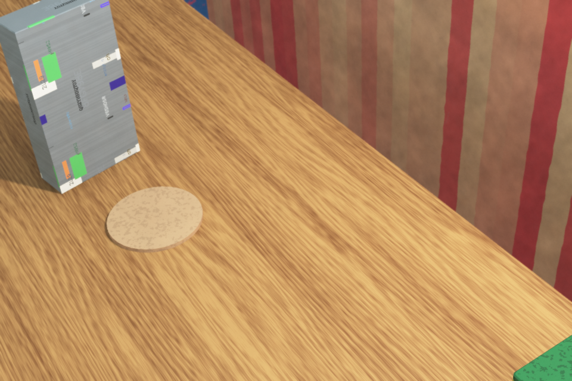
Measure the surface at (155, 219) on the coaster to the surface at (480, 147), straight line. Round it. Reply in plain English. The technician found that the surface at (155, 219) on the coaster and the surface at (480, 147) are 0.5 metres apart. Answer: The surface at (155, 219) on the coaster and the surface at (480, 147) are 0.5 metres apart.
